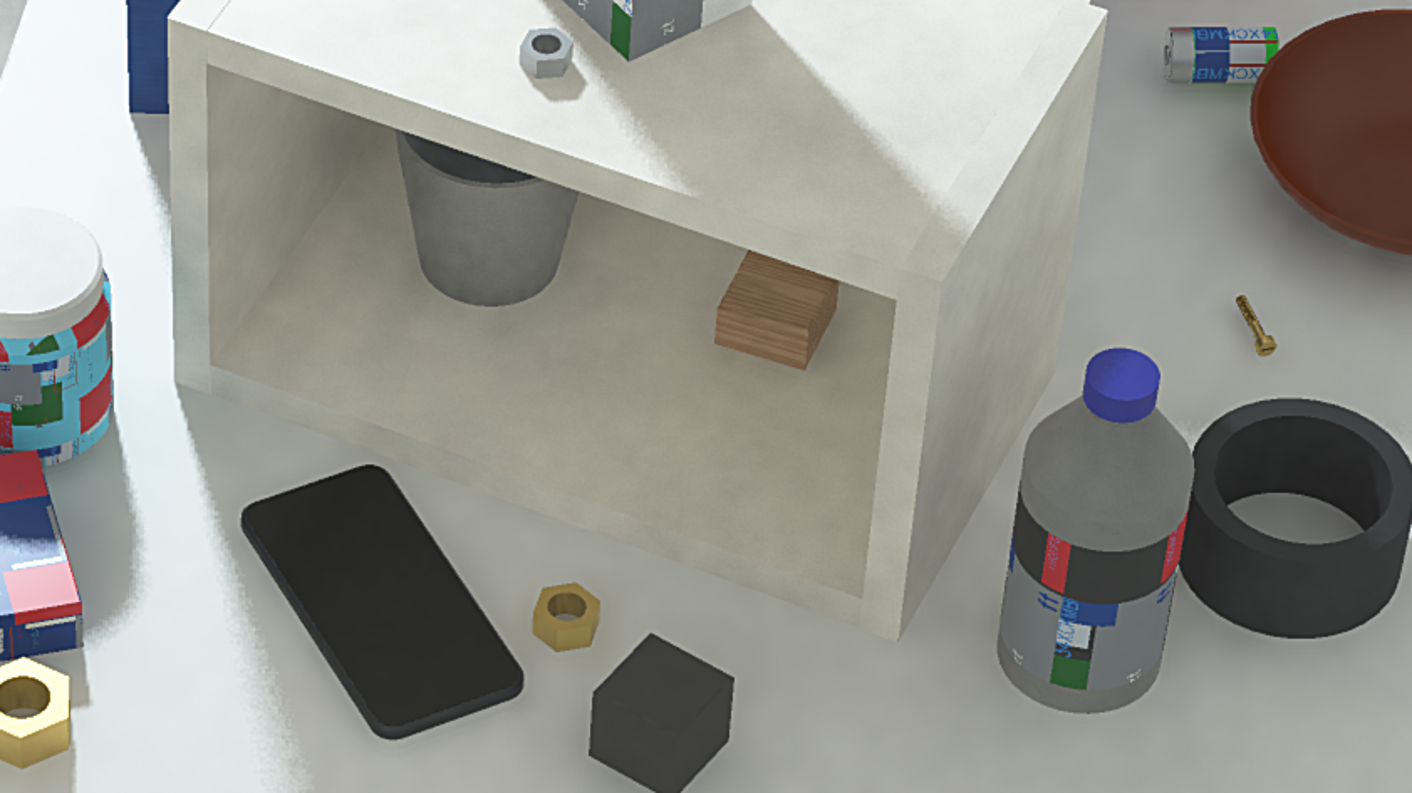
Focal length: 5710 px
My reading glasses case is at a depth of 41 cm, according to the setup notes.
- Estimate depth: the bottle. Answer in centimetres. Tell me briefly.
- 233 cm or so.
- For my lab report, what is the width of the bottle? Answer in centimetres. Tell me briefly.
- Just about 7 cm.
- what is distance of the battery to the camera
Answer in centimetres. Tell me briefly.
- Close to 265 cm.
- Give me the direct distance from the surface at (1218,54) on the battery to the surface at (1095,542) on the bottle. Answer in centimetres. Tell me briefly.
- Estimated: 41 cm.
